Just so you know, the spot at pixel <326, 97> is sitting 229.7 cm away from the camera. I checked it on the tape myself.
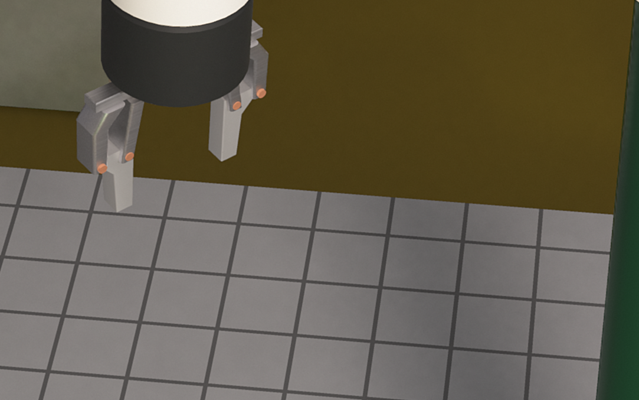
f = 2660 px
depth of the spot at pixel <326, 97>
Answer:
The stated value is 229.7 cm.
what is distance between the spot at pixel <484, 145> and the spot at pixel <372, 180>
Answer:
I get 10.5 cm.
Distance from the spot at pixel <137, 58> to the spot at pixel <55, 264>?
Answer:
I get 29.1 cm.
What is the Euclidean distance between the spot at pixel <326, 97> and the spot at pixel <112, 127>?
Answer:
I get 121.8 cm.
